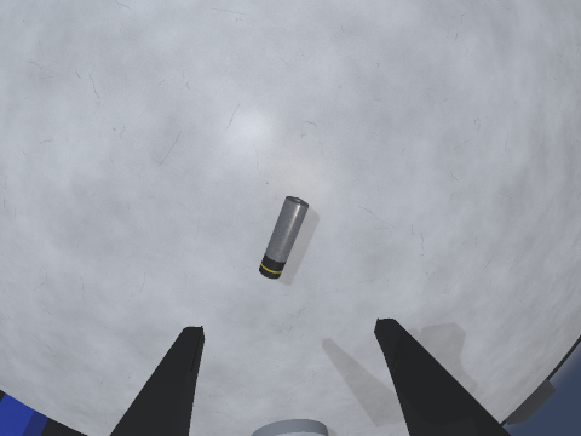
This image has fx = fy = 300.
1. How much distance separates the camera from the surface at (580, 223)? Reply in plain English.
It's roughly 238 millimetres from the lens.
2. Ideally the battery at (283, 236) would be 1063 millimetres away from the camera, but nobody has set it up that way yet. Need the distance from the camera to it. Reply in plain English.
It's 171 millimetres away.
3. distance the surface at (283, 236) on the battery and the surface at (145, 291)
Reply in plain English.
Somewhere around 106 millimetres.
